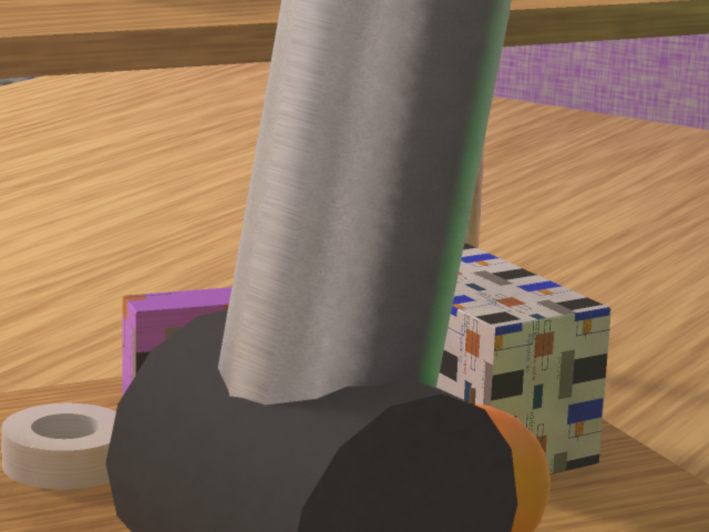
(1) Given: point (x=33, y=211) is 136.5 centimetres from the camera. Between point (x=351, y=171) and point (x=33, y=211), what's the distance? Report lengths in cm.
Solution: 92.6
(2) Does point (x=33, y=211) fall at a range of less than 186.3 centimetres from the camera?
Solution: yes
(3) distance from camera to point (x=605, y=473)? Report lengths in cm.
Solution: 91.7
